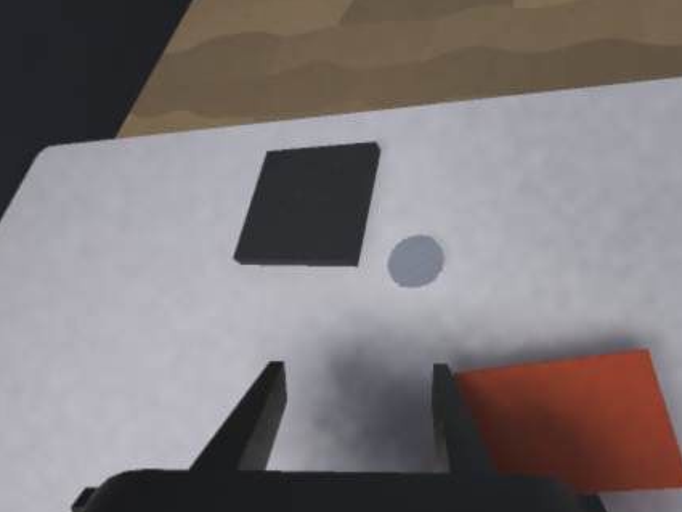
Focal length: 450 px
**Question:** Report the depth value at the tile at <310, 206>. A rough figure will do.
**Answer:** About 0.21 m

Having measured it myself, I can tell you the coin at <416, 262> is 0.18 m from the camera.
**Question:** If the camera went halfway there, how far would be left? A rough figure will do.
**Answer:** 0.09 m

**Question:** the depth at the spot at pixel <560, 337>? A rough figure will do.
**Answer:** About 0.15 m

